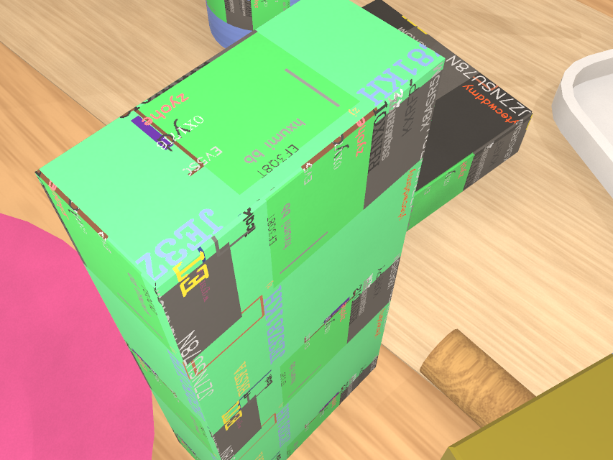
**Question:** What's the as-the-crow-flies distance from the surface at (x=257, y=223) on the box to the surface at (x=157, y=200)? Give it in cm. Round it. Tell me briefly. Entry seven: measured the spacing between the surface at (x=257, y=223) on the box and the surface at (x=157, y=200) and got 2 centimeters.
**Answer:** Straight line: 2 centimeters.

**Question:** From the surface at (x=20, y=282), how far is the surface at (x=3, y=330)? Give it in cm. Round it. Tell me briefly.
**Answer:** 2 centimeters

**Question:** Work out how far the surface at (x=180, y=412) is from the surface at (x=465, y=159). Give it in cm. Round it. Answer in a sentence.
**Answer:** It comes to 20 centimeters.

